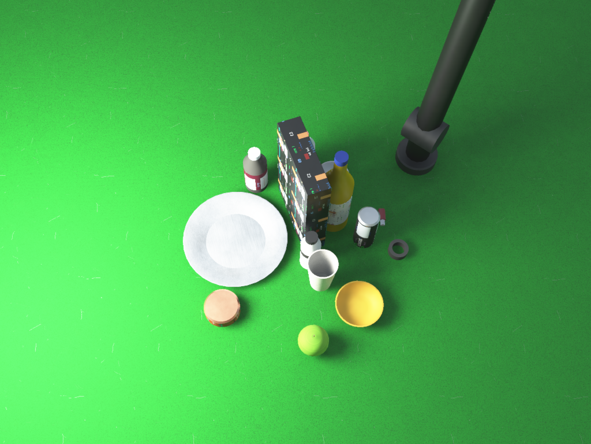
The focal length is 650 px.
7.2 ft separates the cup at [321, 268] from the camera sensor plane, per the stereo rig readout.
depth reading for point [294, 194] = 6.8 ft
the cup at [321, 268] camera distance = 7.2 ft
